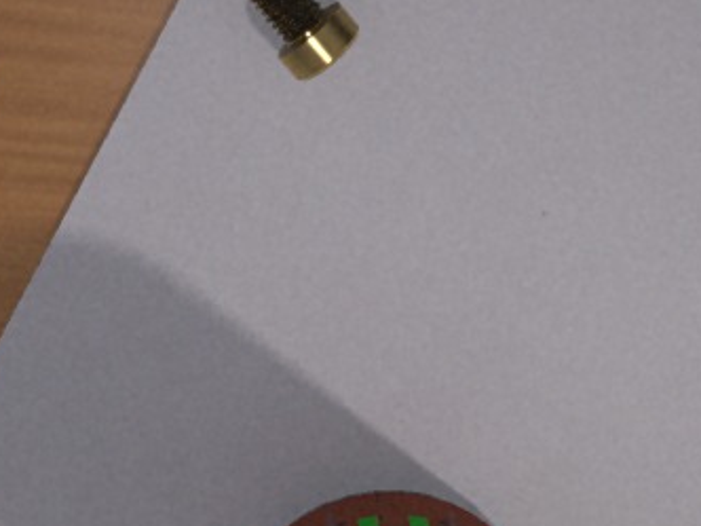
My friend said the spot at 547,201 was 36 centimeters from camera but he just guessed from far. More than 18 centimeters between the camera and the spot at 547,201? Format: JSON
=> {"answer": true}
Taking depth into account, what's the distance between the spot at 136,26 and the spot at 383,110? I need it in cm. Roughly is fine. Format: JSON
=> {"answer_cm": 5}
